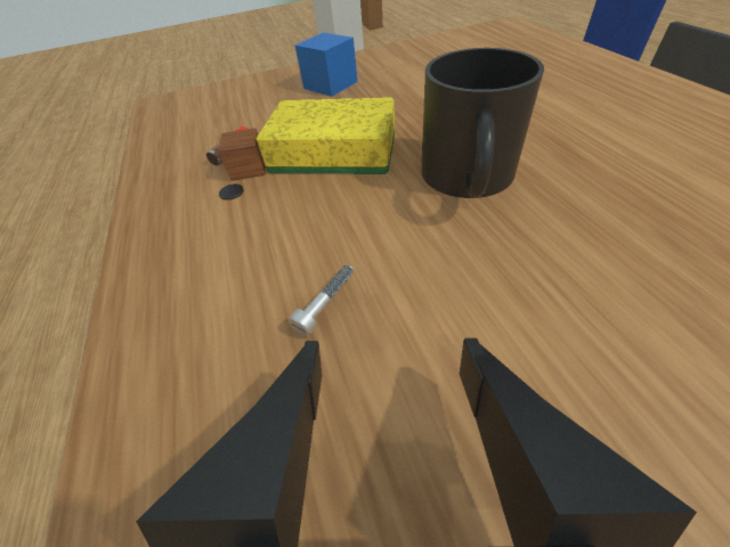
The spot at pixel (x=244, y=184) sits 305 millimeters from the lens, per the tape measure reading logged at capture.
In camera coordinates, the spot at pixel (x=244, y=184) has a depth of 305 millimeters.
